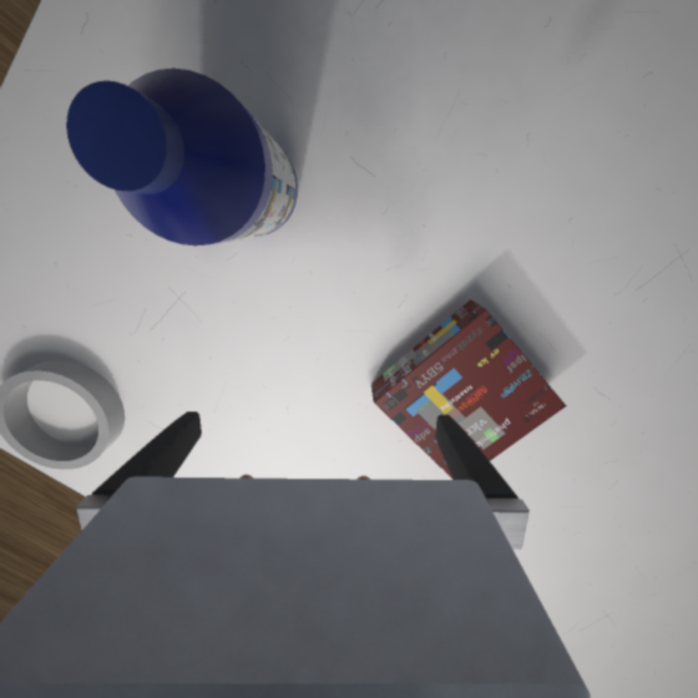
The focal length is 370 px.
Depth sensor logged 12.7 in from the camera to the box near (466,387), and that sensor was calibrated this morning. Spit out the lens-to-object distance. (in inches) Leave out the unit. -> 12.7
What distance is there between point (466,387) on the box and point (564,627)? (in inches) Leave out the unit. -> 16
